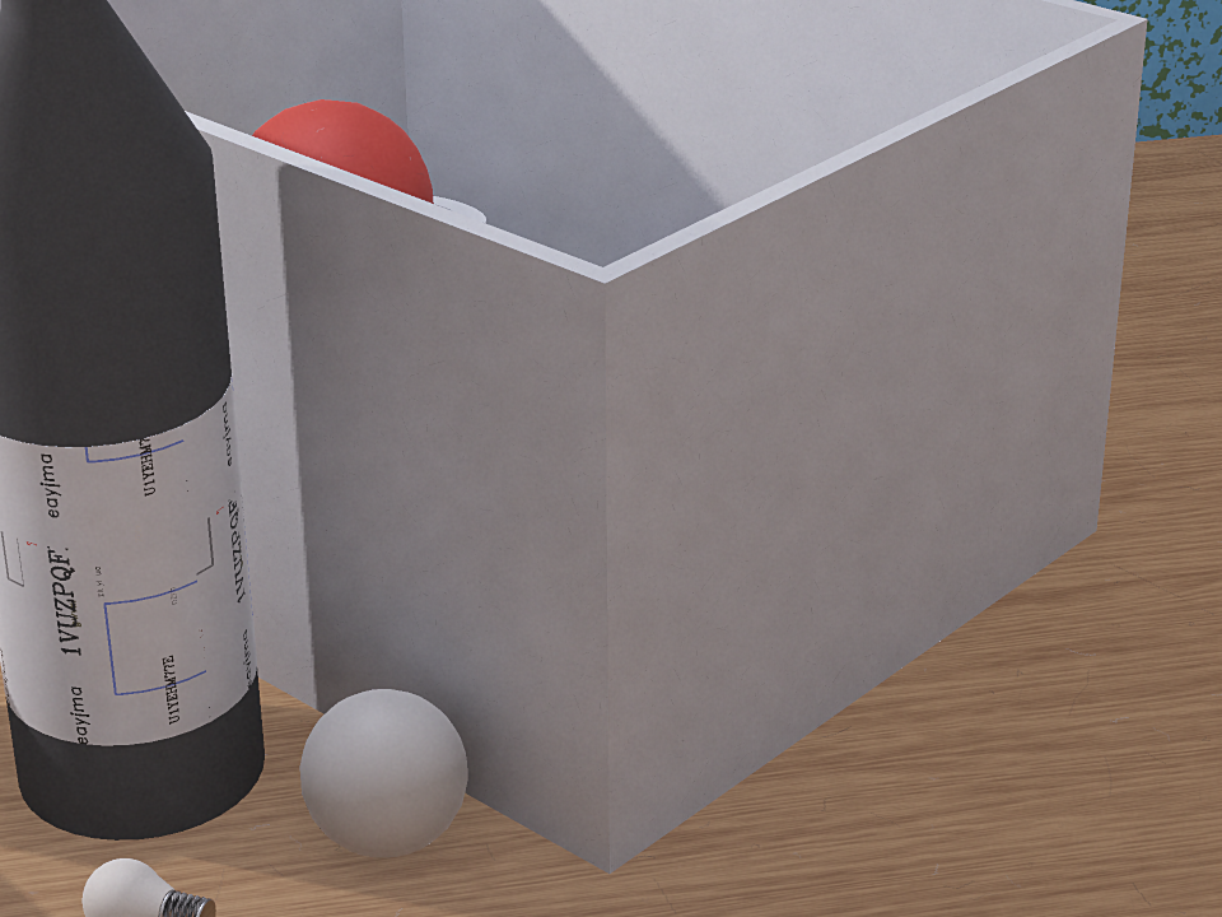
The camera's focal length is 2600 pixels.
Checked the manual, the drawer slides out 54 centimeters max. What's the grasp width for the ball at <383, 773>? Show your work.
Depth: about 86.5 cm
Opposite edges: (301, 773), (466, 773)
Size in the image = 466 - 301 = 165 px
Actual size = depth * size in the image / focal length = 86.5 * 165 / 2600 = 5.5 cm
